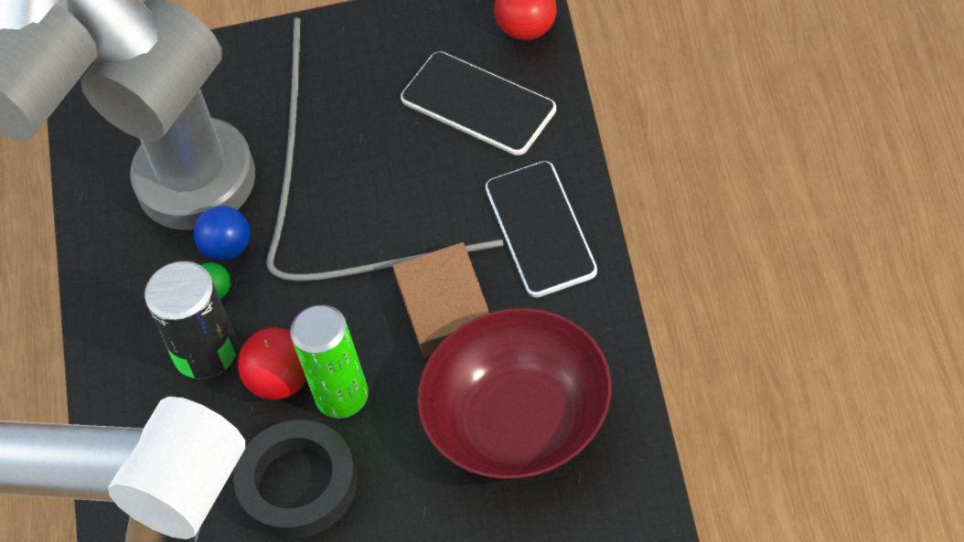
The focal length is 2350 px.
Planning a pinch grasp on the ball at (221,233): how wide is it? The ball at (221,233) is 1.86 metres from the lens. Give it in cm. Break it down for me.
Depth = 186.0 cm (your figure)
Edges: (194, 233), (249, 233)
Apparent size = 249 - 194 = 55 px
Actual size = depth * apparent size / focal length = 186.0 * 55 / 2350 = 4.4 cm
